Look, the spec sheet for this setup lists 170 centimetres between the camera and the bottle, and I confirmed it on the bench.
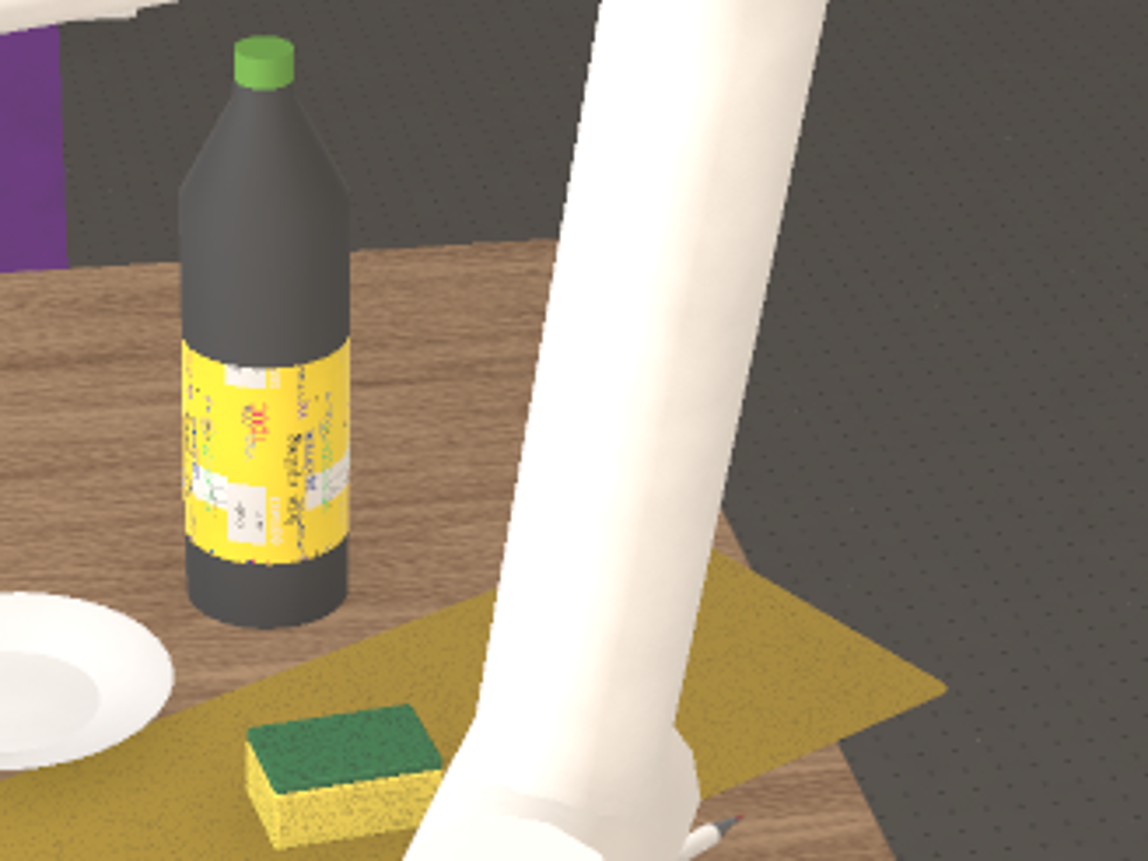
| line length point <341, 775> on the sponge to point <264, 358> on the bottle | 21 centimetres. |
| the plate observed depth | 173 centimetres. |
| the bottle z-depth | 170 centimetres. |
